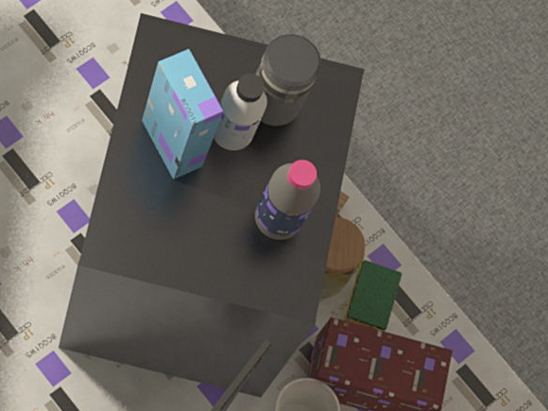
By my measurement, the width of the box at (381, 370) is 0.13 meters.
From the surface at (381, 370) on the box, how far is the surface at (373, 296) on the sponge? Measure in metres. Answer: 0.17 meters
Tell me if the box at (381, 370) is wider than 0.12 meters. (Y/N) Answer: Y
